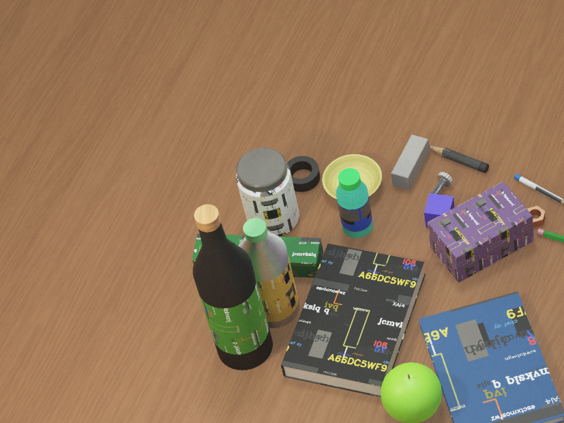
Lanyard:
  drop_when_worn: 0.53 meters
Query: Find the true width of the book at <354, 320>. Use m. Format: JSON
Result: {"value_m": 0.14}
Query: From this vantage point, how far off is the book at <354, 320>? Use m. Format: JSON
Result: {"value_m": 2.36}
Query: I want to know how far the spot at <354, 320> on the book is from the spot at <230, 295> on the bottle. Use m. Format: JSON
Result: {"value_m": 0.21}
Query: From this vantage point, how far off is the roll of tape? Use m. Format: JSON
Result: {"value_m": 2.52}
